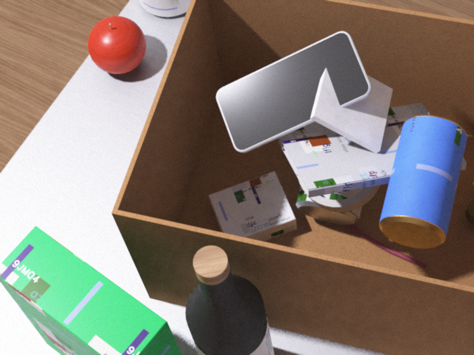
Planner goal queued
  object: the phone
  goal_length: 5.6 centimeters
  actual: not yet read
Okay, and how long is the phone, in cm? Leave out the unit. 15.9
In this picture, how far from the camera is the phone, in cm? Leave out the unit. 111
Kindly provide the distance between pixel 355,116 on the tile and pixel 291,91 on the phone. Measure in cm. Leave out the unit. 7.4
